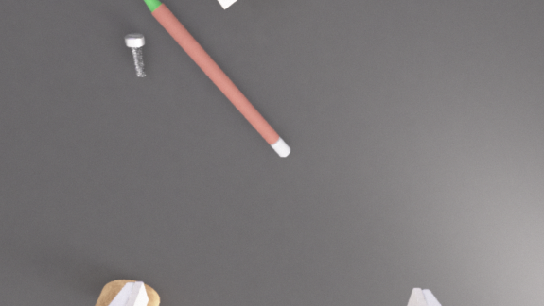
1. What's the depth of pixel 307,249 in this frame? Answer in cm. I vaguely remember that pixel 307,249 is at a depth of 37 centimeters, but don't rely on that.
approx. 29 centimeters
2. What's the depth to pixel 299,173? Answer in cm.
approx. 25 centimeters
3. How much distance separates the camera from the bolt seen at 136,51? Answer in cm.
approx. 19 centimeters
